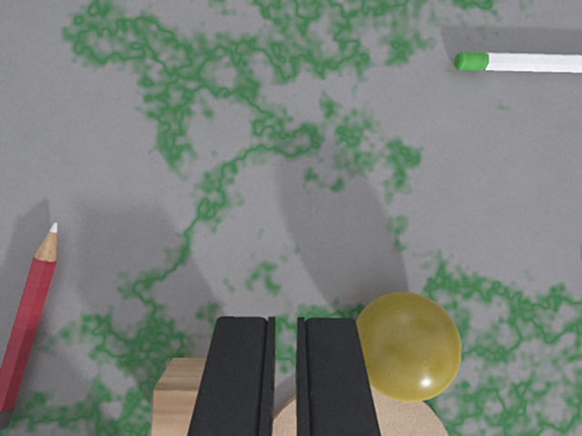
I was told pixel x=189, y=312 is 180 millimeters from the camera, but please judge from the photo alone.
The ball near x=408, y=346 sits 150 millimeters from the camera.
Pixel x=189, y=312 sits 185 millimeters from the camera.
